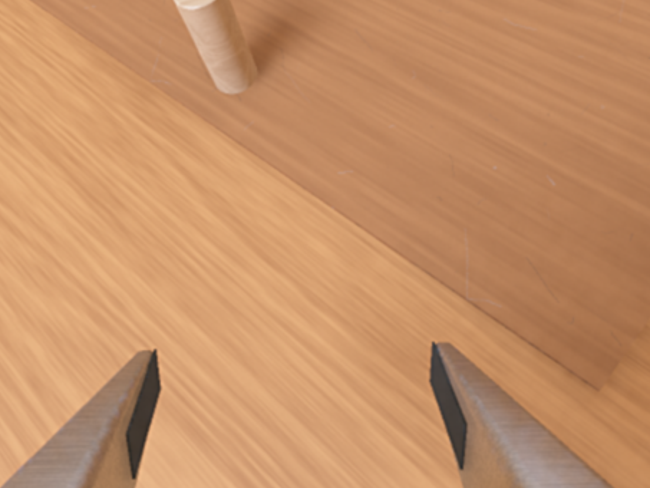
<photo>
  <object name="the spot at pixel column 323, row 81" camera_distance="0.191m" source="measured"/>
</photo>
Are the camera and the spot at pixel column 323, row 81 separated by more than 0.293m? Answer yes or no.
no
